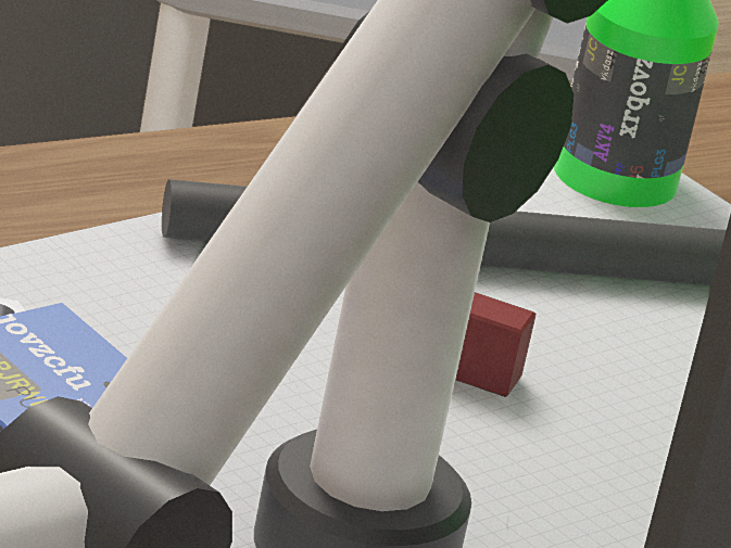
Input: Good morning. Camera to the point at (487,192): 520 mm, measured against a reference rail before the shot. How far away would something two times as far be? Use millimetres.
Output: It works out to 1040 mm.
